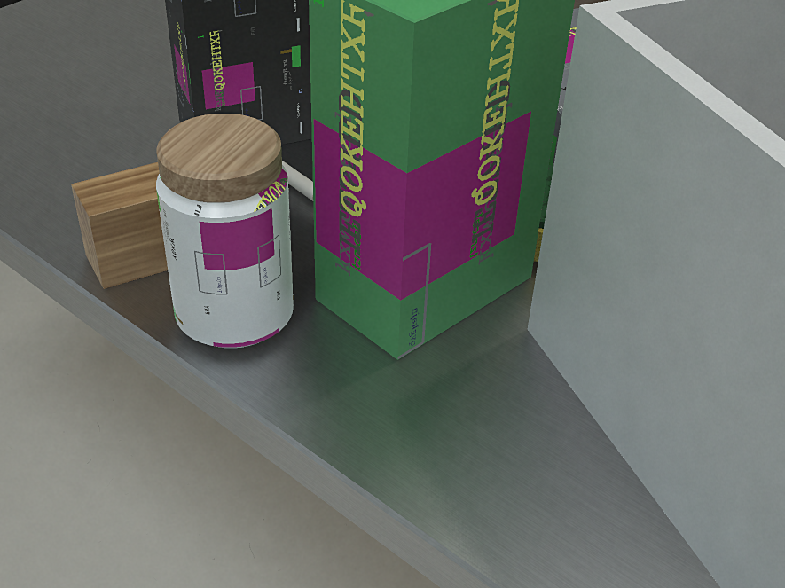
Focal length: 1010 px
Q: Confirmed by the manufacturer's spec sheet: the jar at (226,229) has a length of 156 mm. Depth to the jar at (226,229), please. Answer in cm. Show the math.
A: Real size ≈ 15.6 cm (from the question)
Edges: (218, 113), (230, 348)
Apparent size = √((230 - 218)² + (348 - 113)²) = 235 px
Depth = focal length × real size / apparent size = 1010 × 15.6 / 235 = 67.0 cm
